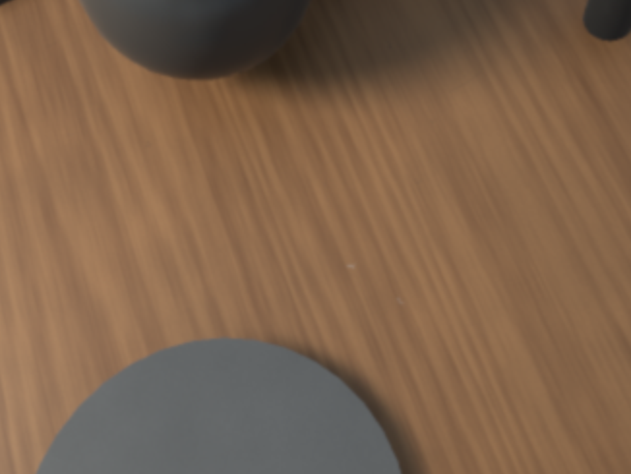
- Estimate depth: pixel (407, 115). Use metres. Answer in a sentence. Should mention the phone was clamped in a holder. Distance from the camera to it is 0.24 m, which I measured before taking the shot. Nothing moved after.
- The camera sees pixel (407, 115) at a depth of 0.24 m.
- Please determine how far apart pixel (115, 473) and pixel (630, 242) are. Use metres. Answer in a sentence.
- The Euclidean distance from pixel (115, 473) to pixel (630, 242) measures 0.139 m.
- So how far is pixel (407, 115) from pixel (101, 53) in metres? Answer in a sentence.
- Taking depth into account, pixel (407, 115) and pixel (101, 53) are 0.093 m apart.
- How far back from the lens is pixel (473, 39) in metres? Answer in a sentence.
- The scene depth at pixel (473, 39) is 0.245 m.
